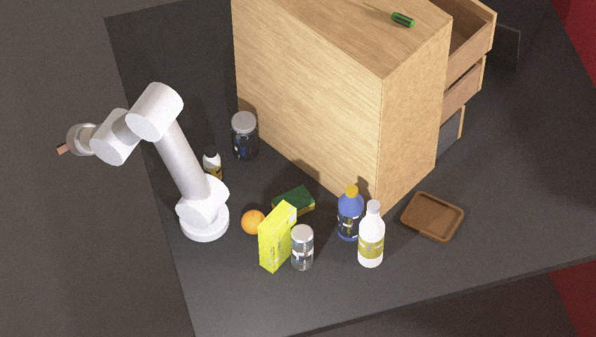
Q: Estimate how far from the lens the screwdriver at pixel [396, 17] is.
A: 3.1 m or so.
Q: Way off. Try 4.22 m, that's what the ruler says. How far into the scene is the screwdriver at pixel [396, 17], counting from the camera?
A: Using the given value, 4.22 m.
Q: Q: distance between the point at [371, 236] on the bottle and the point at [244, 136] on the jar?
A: 0.59 m
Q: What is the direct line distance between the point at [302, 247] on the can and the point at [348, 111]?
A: 0.47 m
